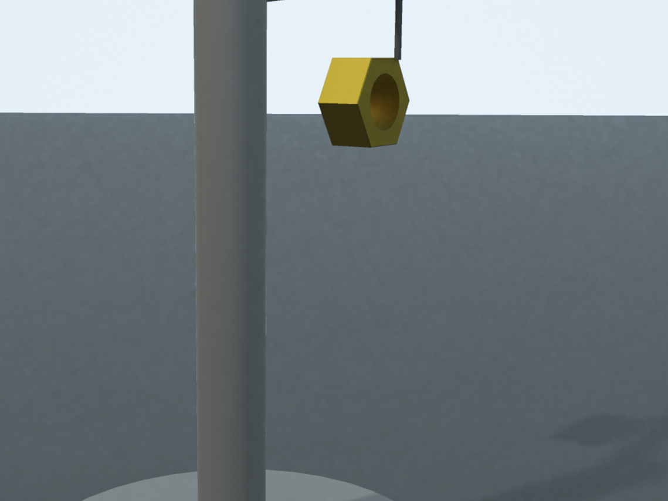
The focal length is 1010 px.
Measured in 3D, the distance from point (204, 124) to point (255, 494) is 115 mm.
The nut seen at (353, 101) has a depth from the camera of 356 mm.
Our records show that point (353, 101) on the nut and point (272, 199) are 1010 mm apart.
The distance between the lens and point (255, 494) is 314 mm.
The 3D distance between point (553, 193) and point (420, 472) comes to 1112 mm.
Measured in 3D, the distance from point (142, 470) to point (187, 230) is 674 mm.
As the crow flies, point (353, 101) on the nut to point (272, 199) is 1010 mm.
